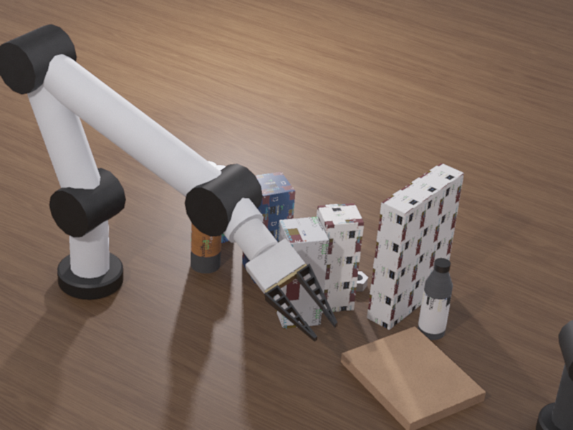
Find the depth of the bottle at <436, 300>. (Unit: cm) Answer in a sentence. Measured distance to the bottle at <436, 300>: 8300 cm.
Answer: 8300 cm can't be right. It looks like about 212 cm.
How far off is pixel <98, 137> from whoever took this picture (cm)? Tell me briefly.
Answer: Roughly 272 cm.
